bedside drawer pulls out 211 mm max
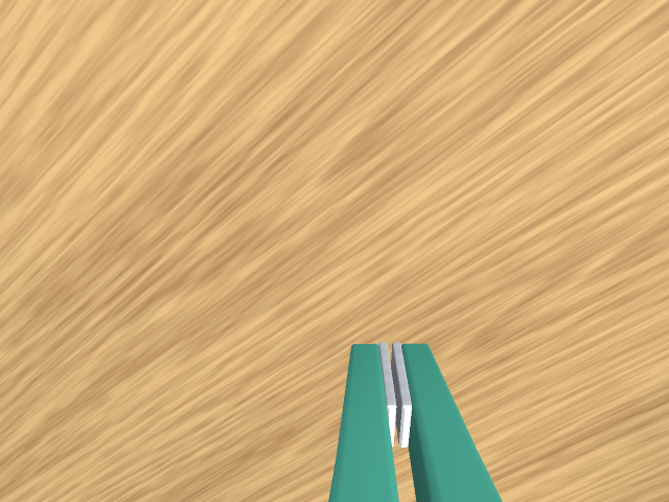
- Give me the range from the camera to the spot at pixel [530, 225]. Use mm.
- 98 mm
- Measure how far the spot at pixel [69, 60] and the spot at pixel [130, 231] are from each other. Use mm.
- 33 mm
